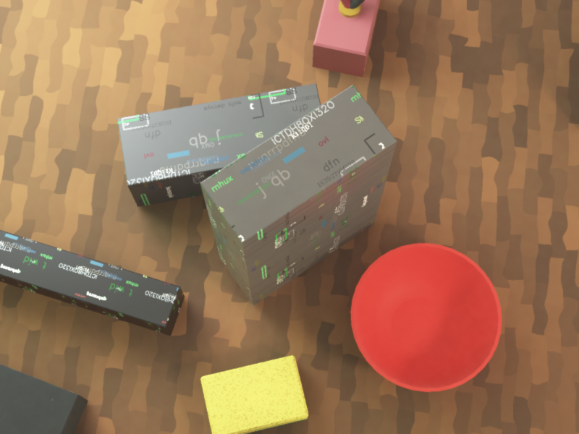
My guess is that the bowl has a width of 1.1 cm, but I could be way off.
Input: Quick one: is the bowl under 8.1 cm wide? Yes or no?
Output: no
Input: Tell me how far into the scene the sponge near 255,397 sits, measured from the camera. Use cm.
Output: approximately 91.9 cm
